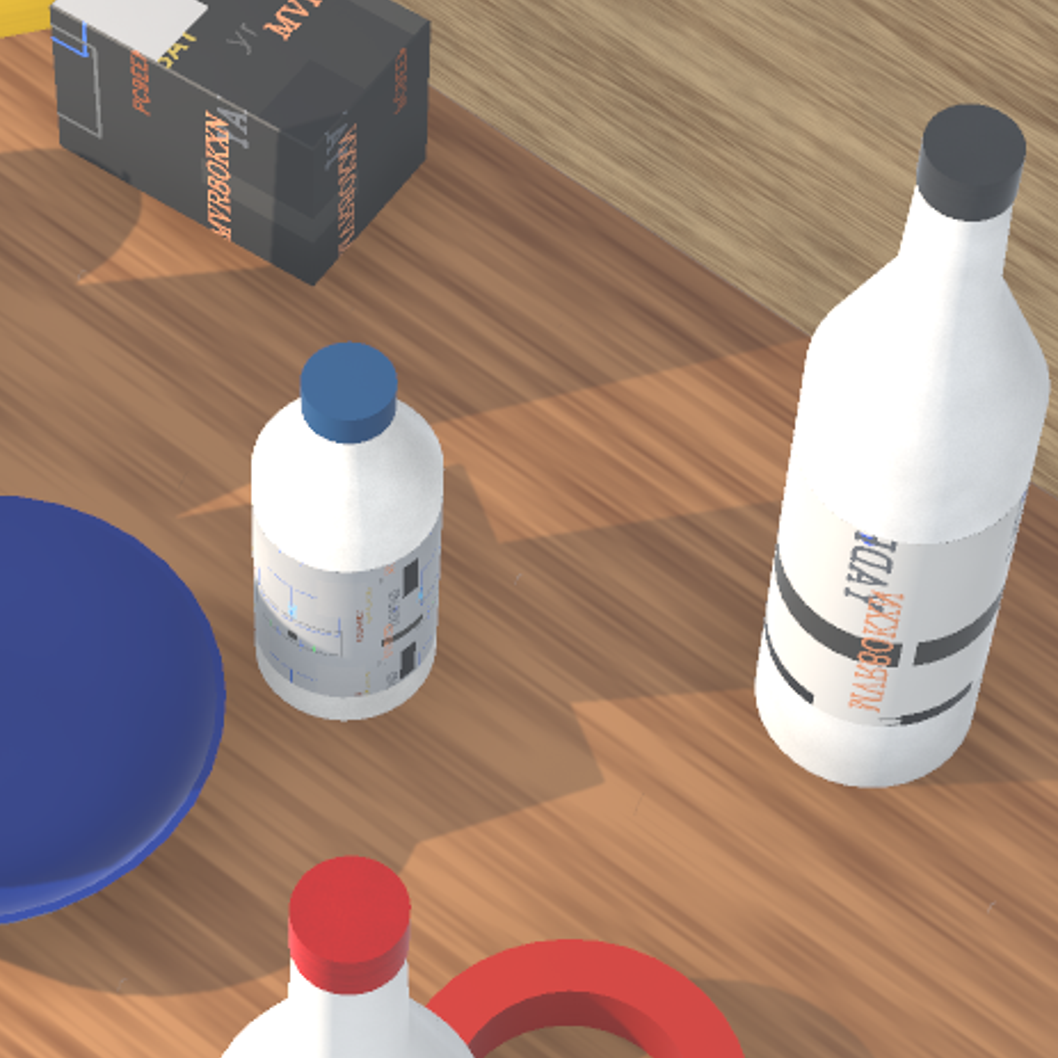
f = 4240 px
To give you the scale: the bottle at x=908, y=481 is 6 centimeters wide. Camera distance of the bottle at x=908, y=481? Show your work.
Real span = 6.0 cm (your figure)
Endpoints: (799, 417), (1030, 472)
Span in the image = √((1030 - 799)² + (472 - 417)²) = 237 px
Depth = focal length · real span / span in the image = 4240 · 6.0 / 237 = 107.3 cm
